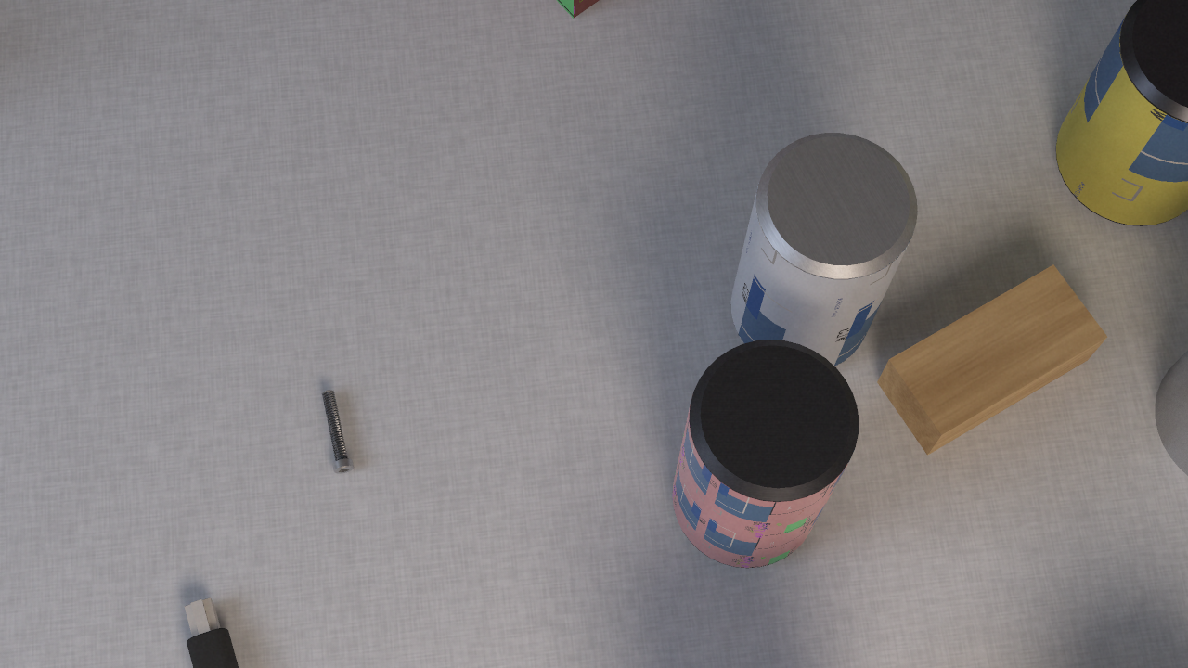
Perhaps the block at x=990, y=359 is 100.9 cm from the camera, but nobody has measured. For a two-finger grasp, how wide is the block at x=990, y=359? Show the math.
Distance from the camera ≈ 74.9 cm
Edge pixels: (966, 315), (1016, 401)
Apparent size = √((1016 - 966)² + (401 - 315)²) = 99 px
Focal length ≈ 1660 px
Actual size = distance from the camera × apparent size / focal length = 74.9 × 99 / 1660 = 4.5 cm
